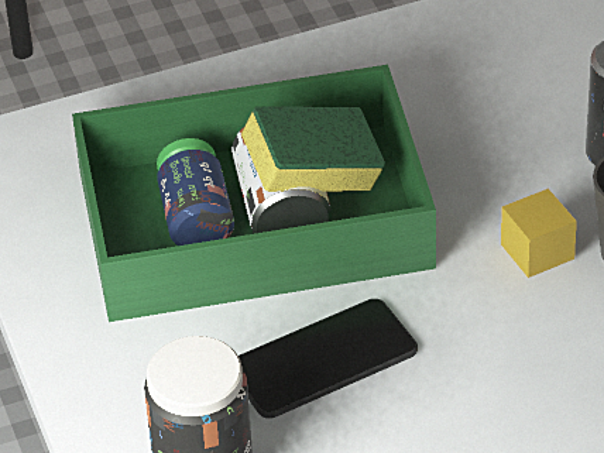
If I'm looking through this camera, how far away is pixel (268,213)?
2.3 m
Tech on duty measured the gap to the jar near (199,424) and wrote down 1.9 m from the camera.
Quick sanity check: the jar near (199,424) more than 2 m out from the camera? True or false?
False
